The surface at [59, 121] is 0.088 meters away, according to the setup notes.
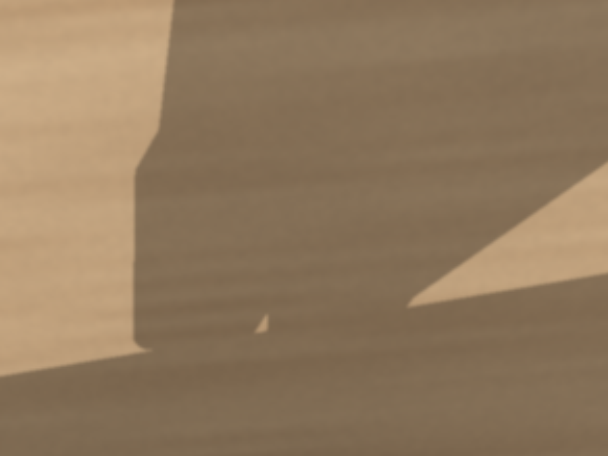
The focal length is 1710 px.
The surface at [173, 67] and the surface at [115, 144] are 0.005 meters apart.
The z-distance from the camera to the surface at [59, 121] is 0.088 meters.
